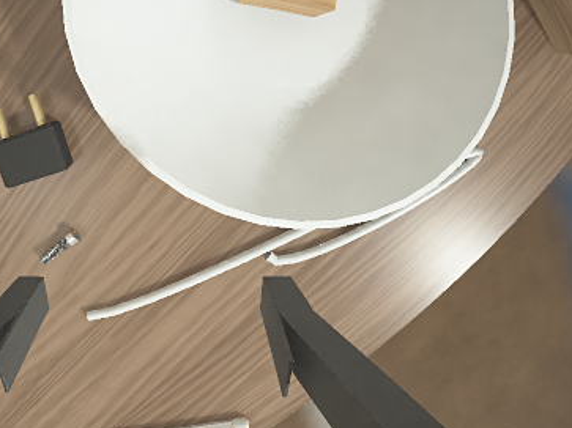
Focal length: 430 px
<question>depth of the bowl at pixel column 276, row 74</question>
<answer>It's 17.9 centimeters away.</answer>
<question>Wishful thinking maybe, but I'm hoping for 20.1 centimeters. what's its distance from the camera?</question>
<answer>I'd say 17.9 centimeters.</answer>
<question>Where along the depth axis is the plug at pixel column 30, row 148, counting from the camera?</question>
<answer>About 15.8 centimeters.</answer>
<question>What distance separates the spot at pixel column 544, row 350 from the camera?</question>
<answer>48 centimeters from the camera.</answer>
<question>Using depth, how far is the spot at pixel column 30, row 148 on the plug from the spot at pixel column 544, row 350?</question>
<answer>About 59.4 centimeters apart.</answer>
